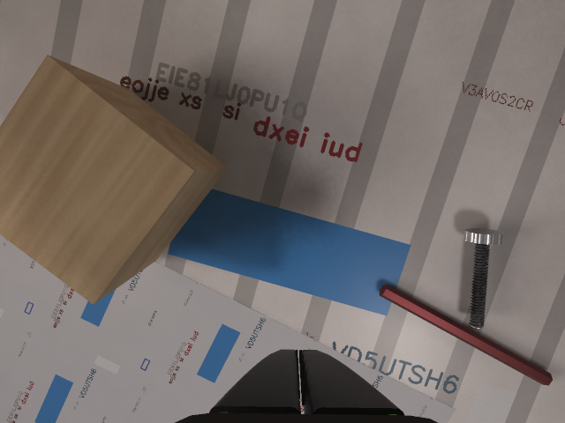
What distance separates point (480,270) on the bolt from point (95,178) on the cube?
About 0.148 m
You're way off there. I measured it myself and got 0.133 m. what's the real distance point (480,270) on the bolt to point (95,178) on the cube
0.133 m
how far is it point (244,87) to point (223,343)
About 0.103 m
